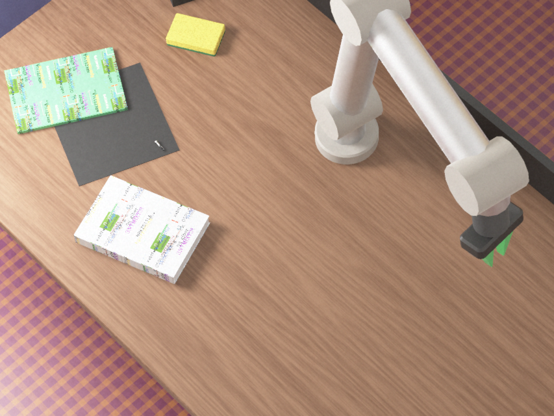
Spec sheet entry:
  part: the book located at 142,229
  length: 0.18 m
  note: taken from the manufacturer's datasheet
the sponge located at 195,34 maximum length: 0.09 m
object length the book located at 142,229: 0.18 m
